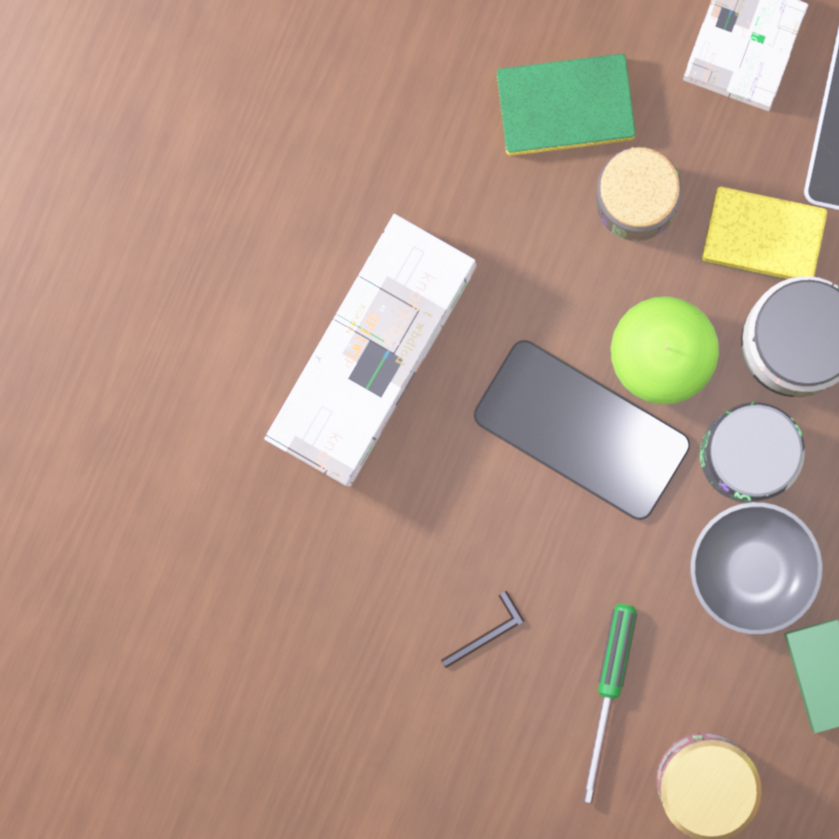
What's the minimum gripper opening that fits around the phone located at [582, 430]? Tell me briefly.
It's about 0.08 m across.
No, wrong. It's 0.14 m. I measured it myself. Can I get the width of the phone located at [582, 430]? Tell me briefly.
The stated value is 0.14 m.
